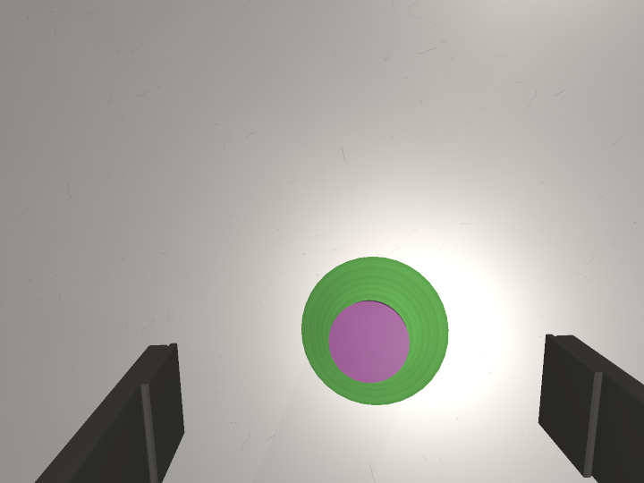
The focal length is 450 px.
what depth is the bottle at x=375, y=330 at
16.9 centimetres

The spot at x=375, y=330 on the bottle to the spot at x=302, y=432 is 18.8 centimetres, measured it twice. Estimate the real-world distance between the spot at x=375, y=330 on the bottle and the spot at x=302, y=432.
18.8 centimetres

